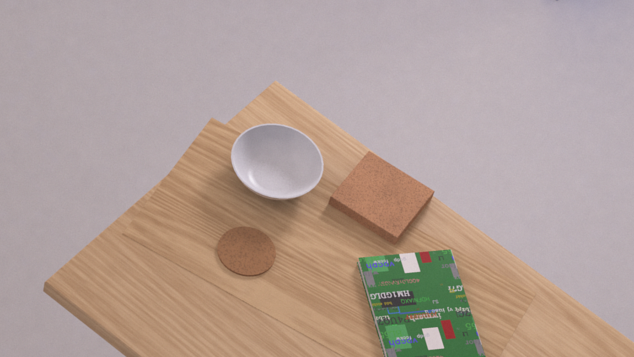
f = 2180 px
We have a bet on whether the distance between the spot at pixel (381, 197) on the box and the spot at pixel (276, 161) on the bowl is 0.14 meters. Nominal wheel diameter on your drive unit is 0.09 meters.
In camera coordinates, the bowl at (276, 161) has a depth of 3.63 meters.
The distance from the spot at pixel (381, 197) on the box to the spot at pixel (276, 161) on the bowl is 0.19 meters.
